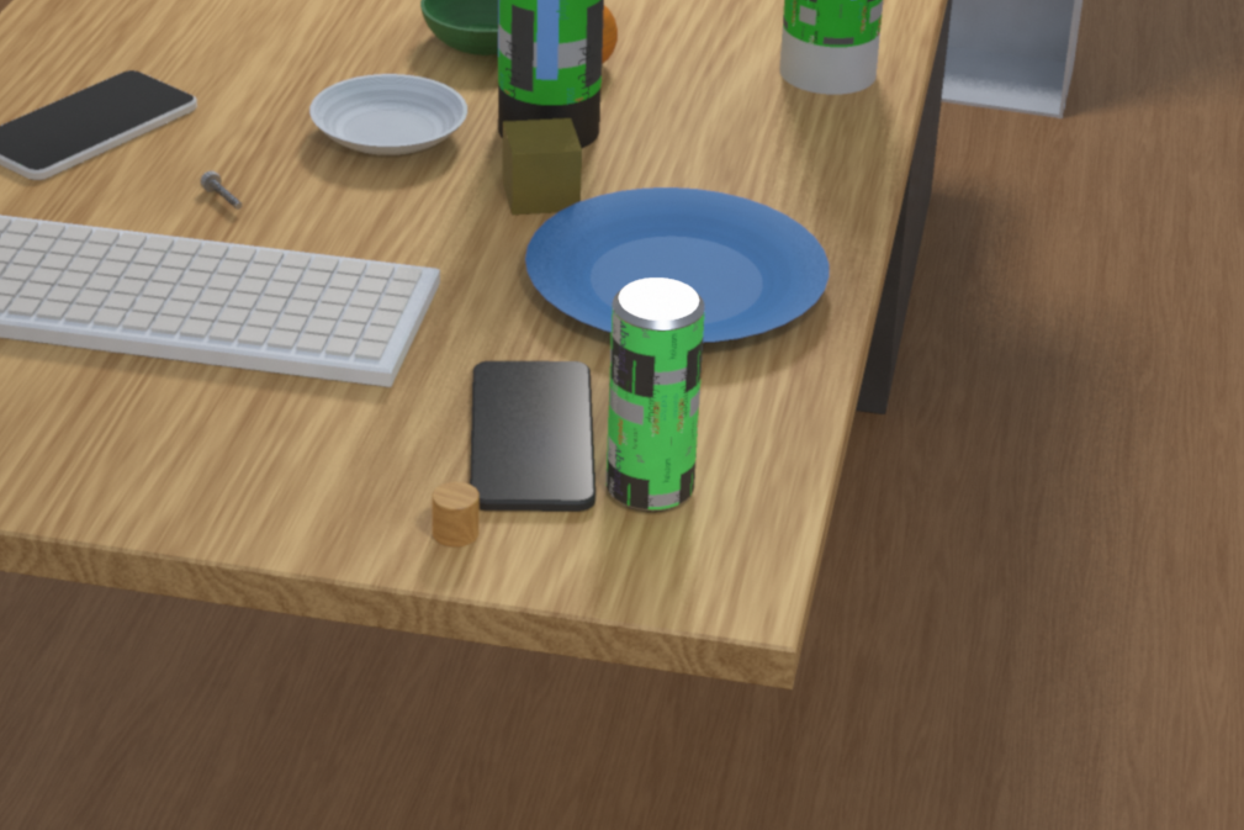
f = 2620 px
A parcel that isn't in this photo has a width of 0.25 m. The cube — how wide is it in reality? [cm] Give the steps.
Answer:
Depth ≈ 182.2 cm
Edge pixels: (504, 168), (581, 164)
Span in pixels = √((581 − 504)² + (168 − 164)²) = 77 px
Physical span = depth × span in pixels / focal length = 182.2 × 77 / 2620 = 5.4 cm
